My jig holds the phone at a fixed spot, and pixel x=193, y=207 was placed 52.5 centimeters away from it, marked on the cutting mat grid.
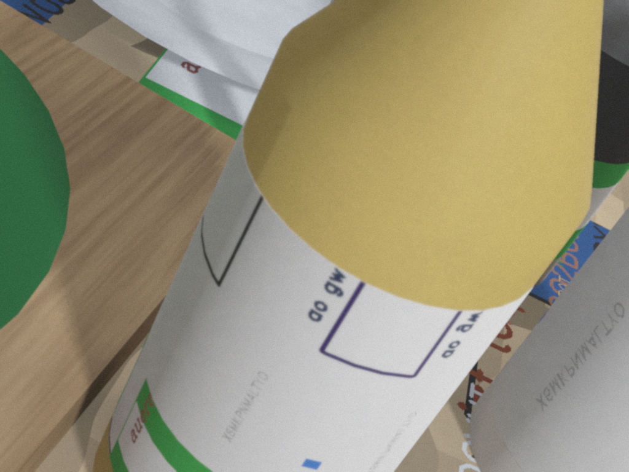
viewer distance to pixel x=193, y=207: 52.5 centimeters
